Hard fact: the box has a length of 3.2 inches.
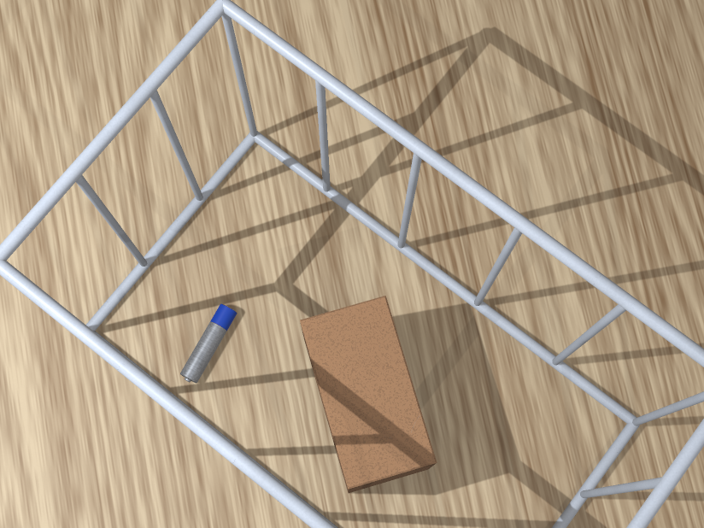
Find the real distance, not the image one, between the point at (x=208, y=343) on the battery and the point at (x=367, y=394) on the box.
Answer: 3.9 inches
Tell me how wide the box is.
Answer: 1.6 inches
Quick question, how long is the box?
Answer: 3.2 inches
